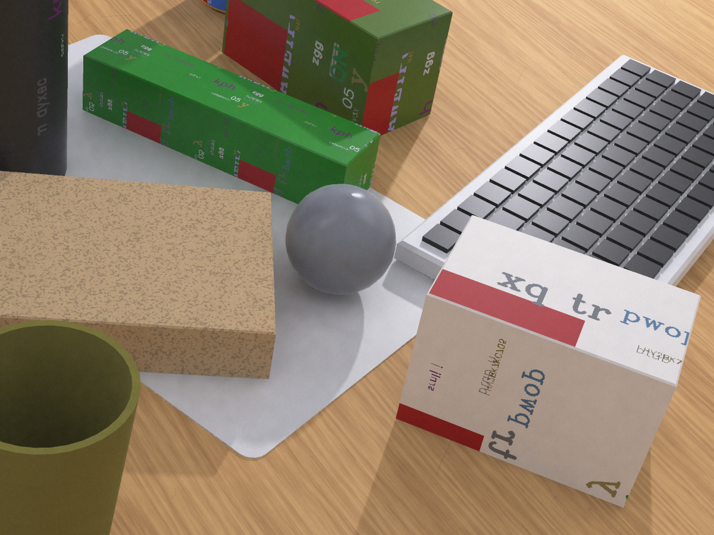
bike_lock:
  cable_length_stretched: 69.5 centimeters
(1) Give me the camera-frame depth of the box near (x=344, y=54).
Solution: 73.5 centimeters
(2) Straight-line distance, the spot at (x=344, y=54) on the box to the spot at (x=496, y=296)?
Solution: 25.1 centimeters
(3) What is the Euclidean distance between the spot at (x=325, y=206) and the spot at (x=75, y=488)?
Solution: 22.5 centimeters
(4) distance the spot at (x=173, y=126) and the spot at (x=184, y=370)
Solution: 18.7 centimeters
